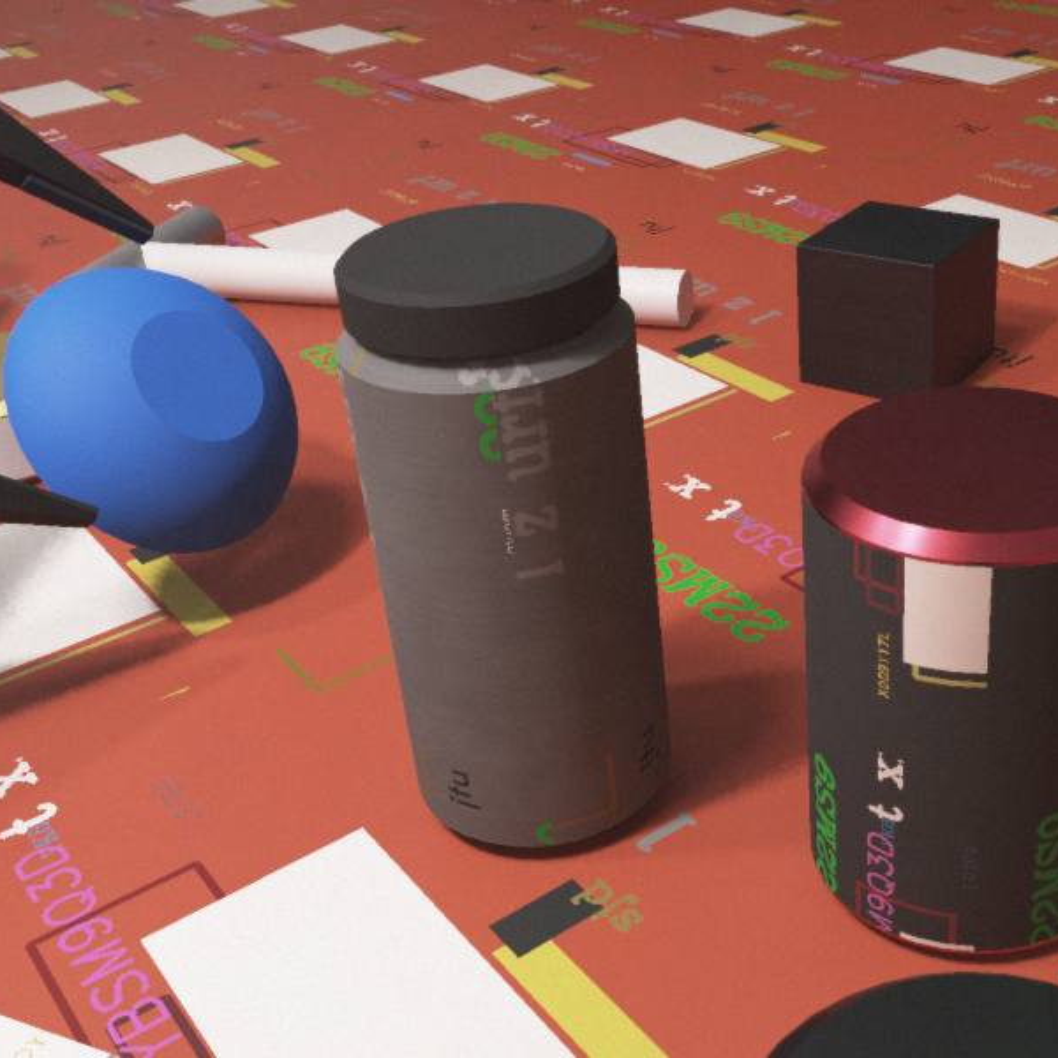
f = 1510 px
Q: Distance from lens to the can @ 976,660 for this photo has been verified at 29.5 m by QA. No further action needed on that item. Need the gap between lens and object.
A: About 29.5 cm, going by the photo. Is 29.5 m a typo?
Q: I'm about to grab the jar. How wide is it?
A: about 6.4 cm
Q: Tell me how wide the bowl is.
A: about 9.4 cm
